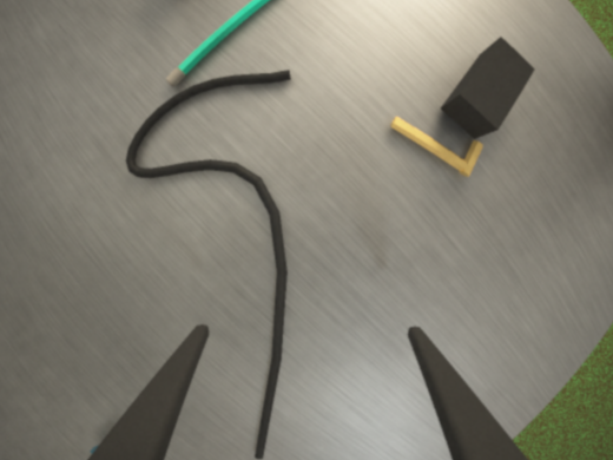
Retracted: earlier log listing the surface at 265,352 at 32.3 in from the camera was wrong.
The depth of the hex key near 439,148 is 6.8 in.
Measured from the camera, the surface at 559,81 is 6.9 in away.
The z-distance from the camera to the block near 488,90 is 5.9 in.
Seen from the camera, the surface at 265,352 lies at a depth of 7.3 in.
